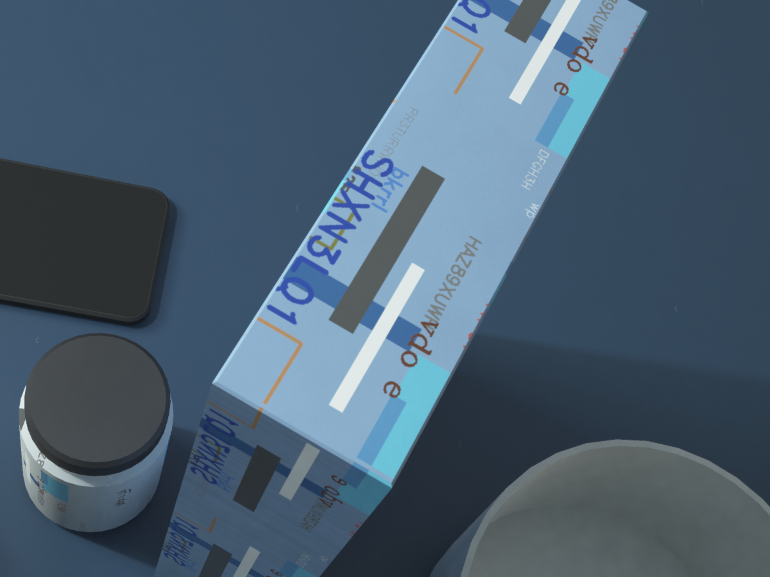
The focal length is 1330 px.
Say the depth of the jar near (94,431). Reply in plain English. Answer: That's 54 centimeters.
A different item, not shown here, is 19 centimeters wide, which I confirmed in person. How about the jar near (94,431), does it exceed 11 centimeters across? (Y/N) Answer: N
